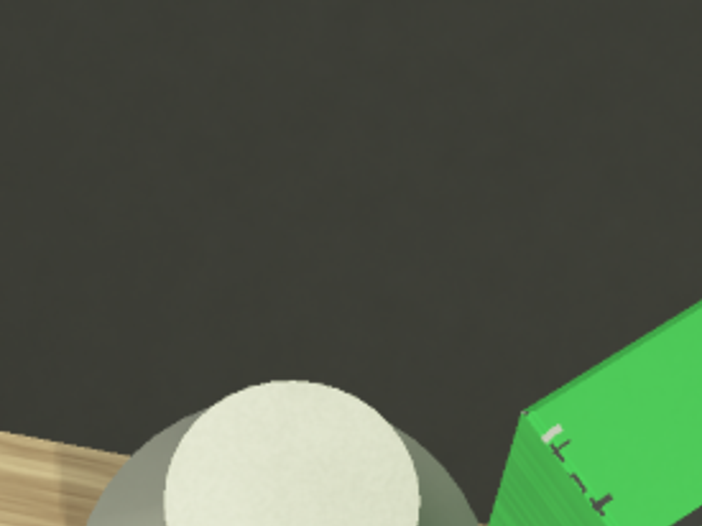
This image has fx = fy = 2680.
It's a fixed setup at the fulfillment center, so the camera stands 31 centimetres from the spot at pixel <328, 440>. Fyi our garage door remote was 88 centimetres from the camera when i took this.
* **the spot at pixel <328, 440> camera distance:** 31 centimetres
